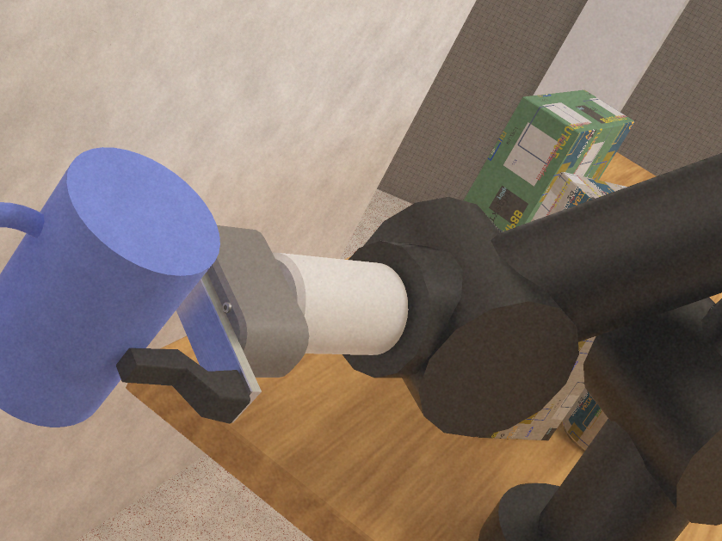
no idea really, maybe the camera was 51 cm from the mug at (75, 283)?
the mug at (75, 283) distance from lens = 43.3 cm
